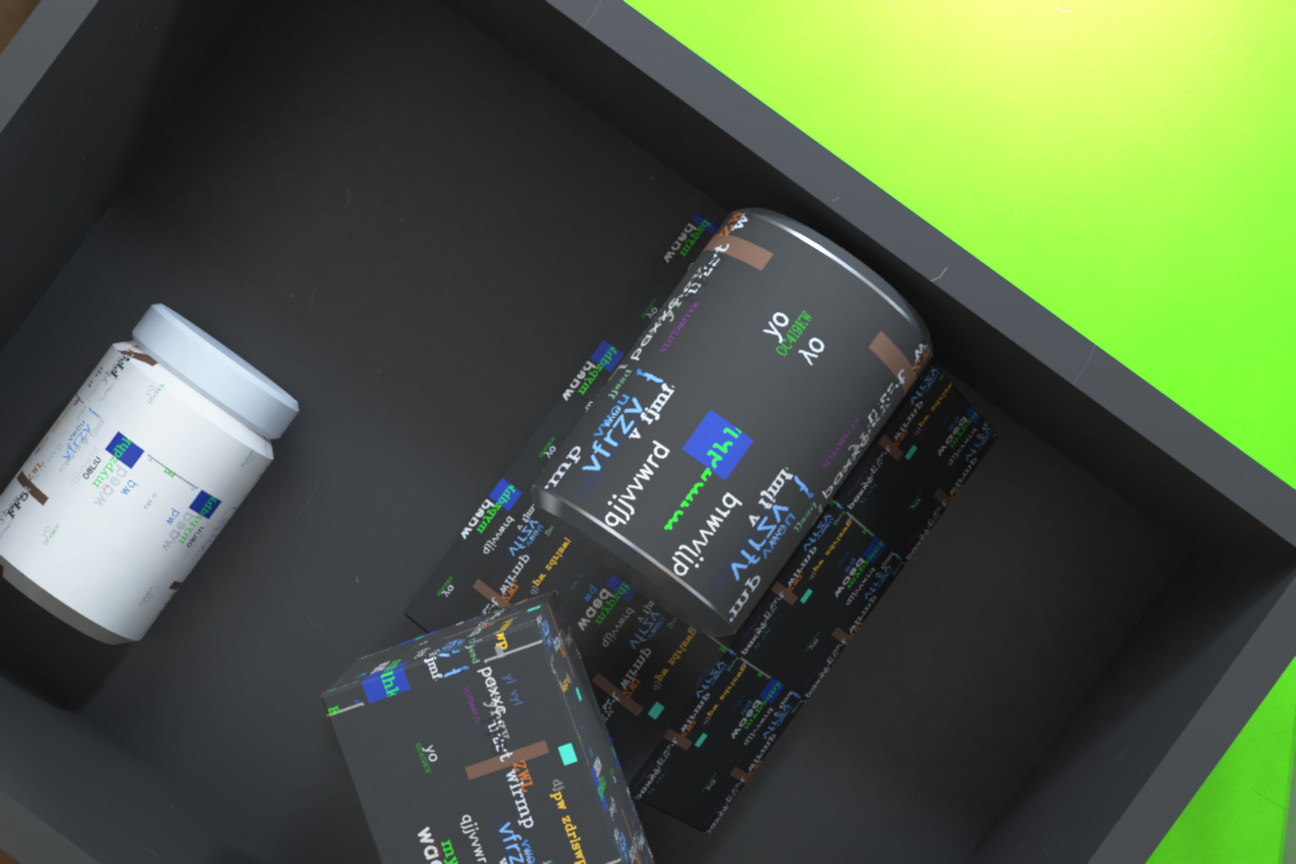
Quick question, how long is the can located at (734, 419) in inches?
Roughly 4.6 inches.
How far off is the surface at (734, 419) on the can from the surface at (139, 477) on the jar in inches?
Roughly 8.5 inches.
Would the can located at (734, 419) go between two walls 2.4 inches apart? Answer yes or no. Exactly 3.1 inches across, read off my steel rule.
No.
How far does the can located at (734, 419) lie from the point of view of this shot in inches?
Roughly 33 inches.
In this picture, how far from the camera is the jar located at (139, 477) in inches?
Roughly 37.5 inches.
